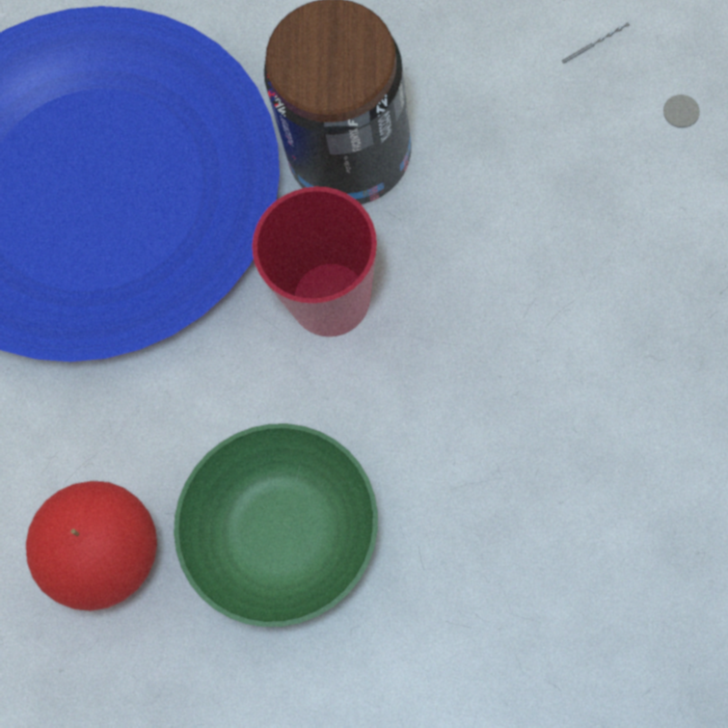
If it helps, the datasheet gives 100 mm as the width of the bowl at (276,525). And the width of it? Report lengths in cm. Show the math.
Physical span ≈ 10.0 cm, as given
Answer: 10.0 cm
